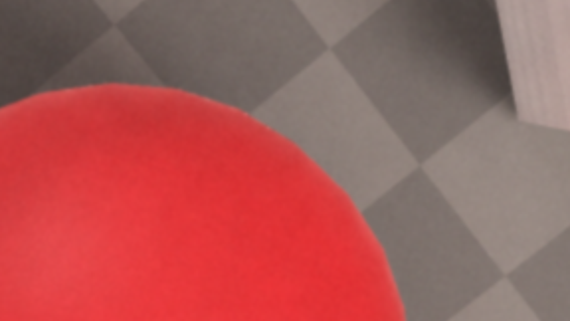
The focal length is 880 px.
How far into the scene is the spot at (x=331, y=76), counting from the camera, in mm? 149
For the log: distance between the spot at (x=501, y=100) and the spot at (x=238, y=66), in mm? 45
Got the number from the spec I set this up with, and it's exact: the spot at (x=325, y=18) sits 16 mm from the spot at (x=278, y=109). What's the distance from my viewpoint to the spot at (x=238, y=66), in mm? 140
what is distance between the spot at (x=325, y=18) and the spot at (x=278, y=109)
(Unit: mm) 16
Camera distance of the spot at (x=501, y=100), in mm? 144
